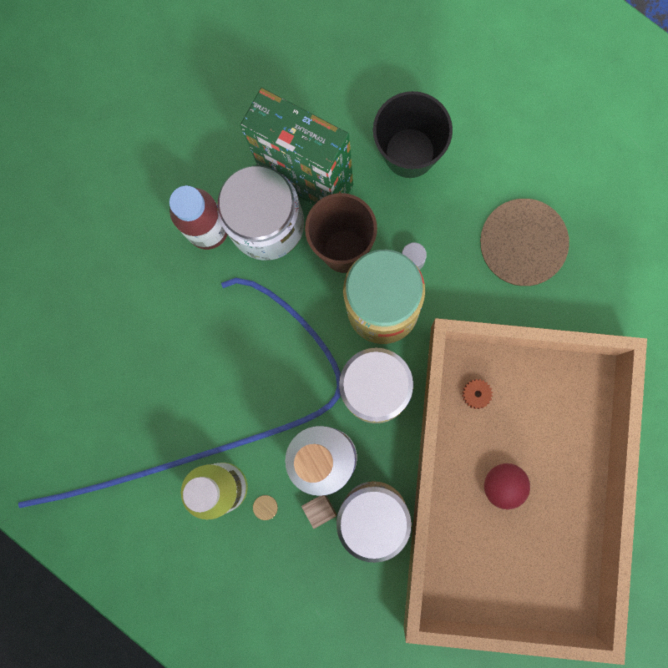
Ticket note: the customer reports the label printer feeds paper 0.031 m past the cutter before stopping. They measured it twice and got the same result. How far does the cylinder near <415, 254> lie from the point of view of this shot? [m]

1.013 m

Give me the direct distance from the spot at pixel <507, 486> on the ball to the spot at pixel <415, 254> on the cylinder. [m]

0.244 m

